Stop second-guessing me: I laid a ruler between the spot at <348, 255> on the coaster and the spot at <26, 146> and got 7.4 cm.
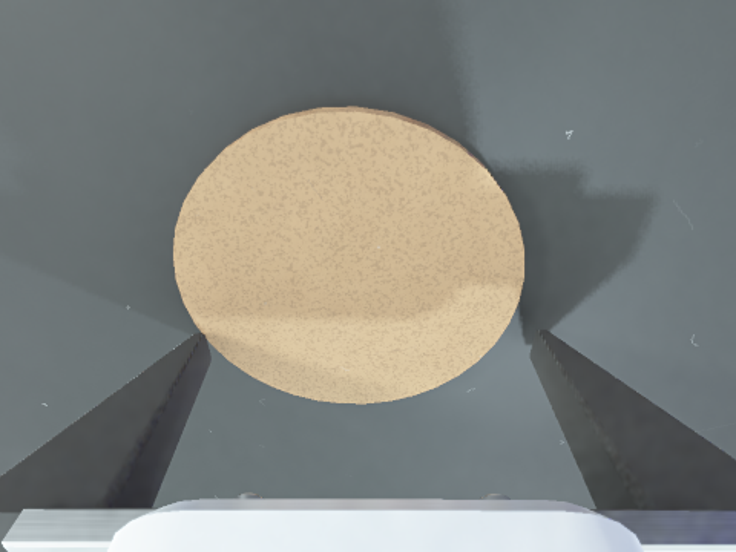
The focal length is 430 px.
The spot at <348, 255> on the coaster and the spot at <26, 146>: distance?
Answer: You said it's 7.4 cm.
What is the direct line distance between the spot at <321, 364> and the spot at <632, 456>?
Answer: I get 7.5 cm.
